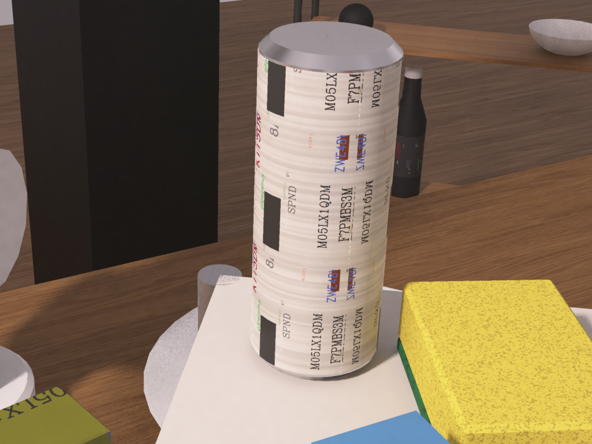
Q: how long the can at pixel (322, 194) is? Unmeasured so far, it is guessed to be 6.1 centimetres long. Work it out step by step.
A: Distance from the camera: about 39.6 cm
Edge pixels: (305, 378), (333, 21)
Size in pixels = sqrt((333 - 305)^2 + (378 - 21)^2) = 358 px
Focal length: about 1020 px
Real size = distance from the camera * size in pixels / focal length = 39.6 * 358 / 1020 = 13.9 cm
